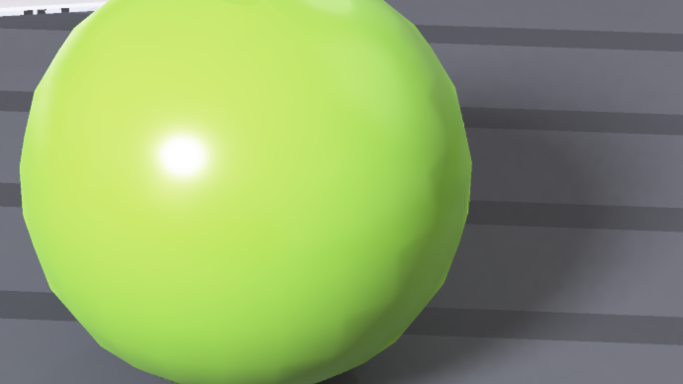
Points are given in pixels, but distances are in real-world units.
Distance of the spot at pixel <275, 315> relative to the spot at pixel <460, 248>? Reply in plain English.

The spot at pixel <460, 248> and the spot at pixel <275, 315> are 7 centimetres apart.

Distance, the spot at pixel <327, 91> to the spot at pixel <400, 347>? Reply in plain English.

The vector from the spot at pixel <327, 91> to the spot at pixel <400, 347> has a length of 5.8 centimetres.

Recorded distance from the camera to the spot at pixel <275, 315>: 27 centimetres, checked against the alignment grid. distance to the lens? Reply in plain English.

Seen from the camera, the spot at pixel <275, 315> lies at a depth of 27 centimetres.

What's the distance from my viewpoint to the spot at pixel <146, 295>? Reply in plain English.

The distance between the lens and the spot at pixel <146, 295> is 27.1 centimetres.

